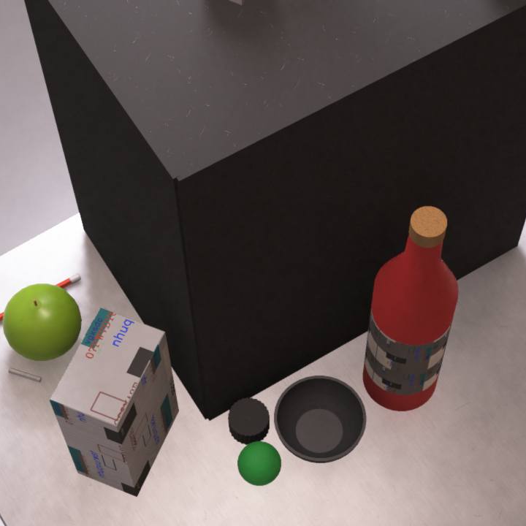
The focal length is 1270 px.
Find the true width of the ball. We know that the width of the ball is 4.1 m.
Roughly 4.1 centimeters. The 4.1 m figure must have the wrong number or unit.
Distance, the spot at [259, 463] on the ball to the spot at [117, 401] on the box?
18.2 centimeters
